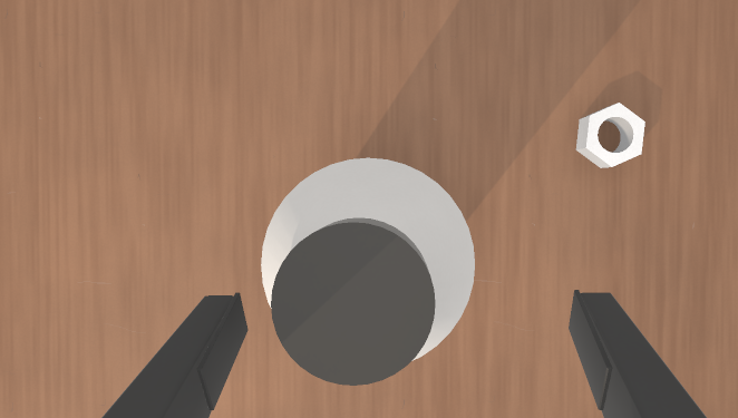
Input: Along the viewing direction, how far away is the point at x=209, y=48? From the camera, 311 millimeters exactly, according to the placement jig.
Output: 311 millimeters
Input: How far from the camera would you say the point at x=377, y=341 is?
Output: Approximately 119 millimeters
